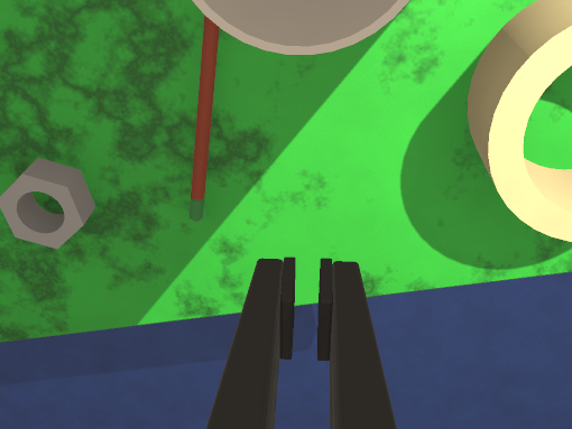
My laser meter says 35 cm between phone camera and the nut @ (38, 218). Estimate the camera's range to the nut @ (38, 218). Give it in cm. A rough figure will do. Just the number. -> 35
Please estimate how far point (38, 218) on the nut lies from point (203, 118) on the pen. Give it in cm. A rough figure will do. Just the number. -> 11
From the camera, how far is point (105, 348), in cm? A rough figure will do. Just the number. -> 145
